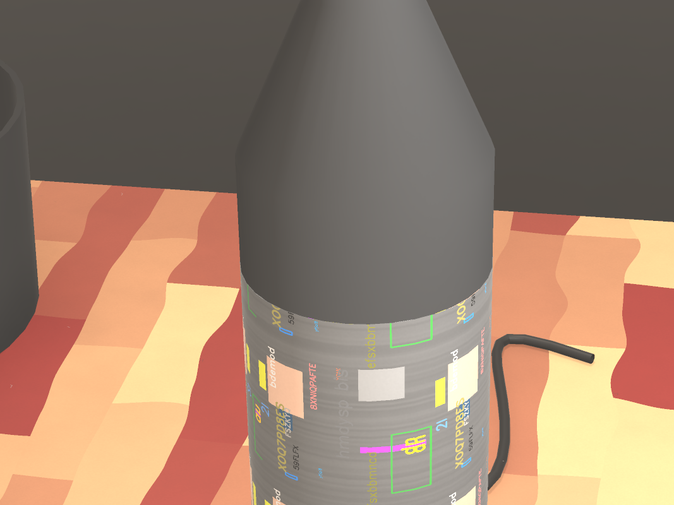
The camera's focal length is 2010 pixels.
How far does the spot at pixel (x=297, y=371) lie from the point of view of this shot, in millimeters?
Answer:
588 millimetres
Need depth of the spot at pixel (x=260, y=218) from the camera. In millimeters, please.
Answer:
573 millimetres
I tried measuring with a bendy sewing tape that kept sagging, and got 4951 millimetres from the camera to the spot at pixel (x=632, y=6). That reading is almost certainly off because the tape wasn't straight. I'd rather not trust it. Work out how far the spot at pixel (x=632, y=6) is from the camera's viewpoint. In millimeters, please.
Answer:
2943 millimetres
